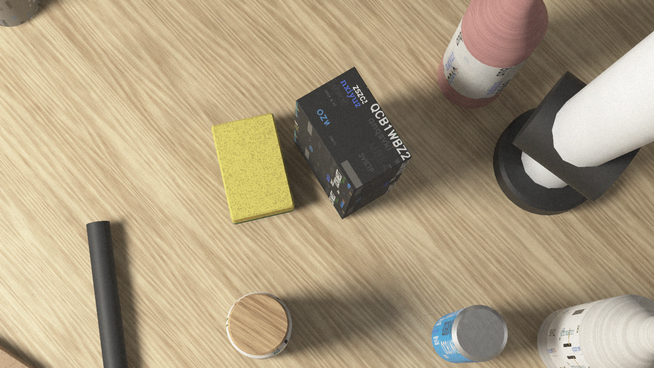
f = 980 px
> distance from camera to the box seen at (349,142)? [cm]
90.9
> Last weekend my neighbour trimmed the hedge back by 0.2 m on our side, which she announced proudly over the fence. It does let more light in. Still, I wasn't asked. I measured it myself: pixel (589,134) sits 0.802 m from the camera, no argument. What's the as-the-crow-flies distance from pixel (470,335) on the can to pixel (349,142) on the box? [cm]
21.1
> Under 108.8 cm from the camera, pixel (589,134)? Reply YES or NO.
YES.
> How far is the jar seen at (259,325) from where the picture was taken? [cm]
91.4
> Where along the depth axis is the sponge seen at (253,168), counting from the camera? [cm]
103.9
